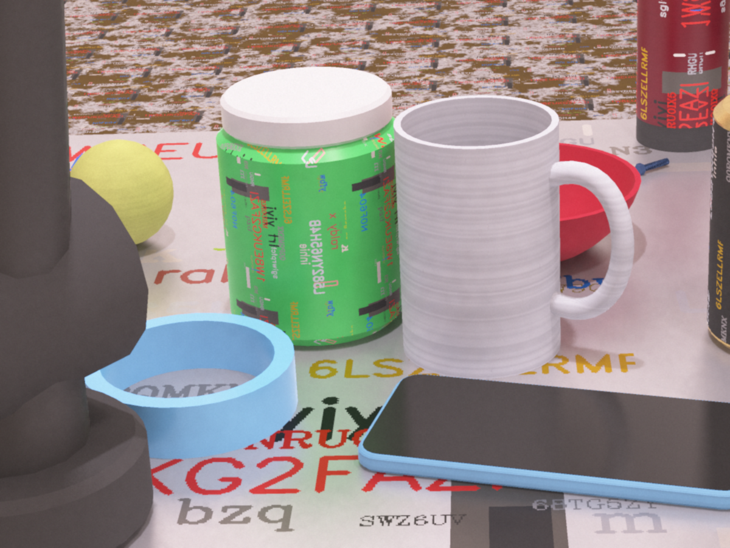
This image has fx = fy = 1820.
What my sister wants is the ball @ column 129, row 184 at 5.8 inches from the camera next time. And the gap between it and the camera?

37.1 inches

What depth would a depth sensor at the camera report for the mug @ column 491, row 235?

30.9 inches

